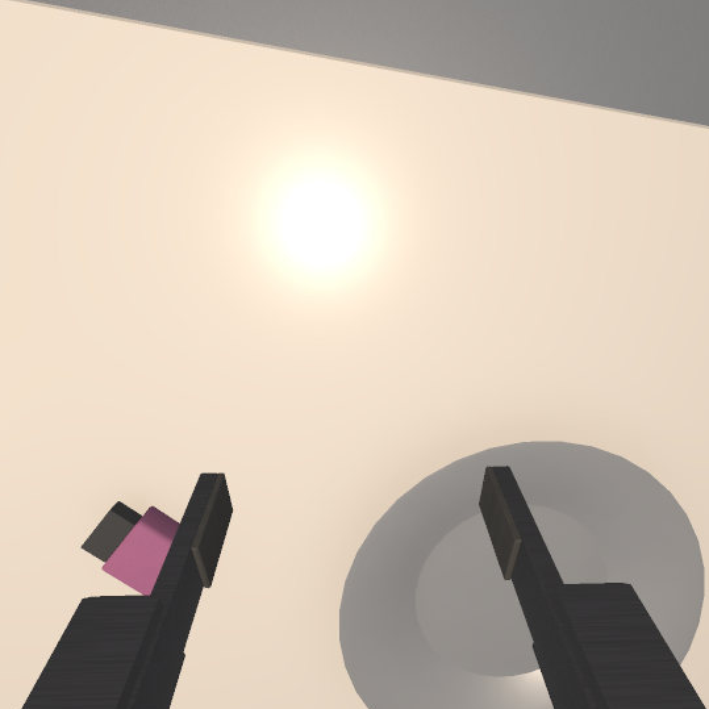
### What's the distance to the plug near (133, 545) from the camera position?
16.9 cm

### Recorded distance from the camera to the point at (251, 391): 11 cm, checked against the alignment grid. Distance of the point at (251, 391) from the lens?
11 cm

